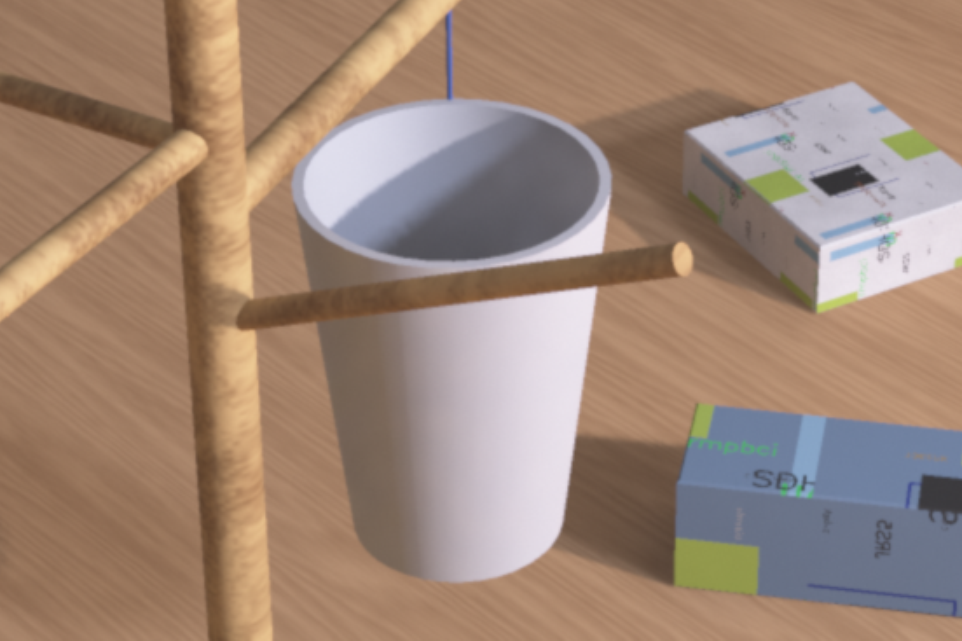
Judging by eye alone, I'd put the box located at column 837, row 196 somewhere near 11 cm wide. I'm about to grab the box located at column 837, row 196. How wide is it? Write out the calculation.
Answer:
Depth ≈ 111.6 cm
Opposite edges: (723, 230), (954, 161)
Size in the image = √((954 - 723)² + (230 - 161)²) = 241 px
Focal length ≈ 3160 px
True size = depth · size in the image / focal length = 111.6 · 241 / 3160 = 8.5 cm
